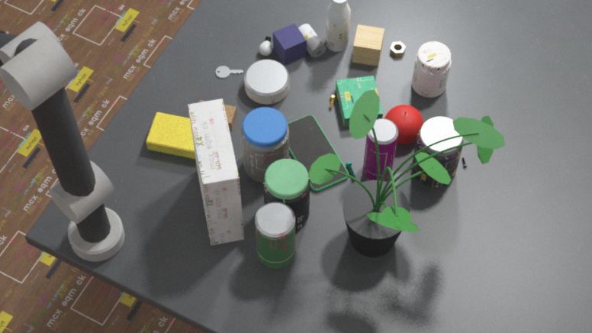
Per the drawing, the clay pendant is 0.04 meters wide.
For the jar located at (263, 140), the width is 0.08 meters.
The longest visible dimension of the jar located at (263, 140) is 0.12 meters.
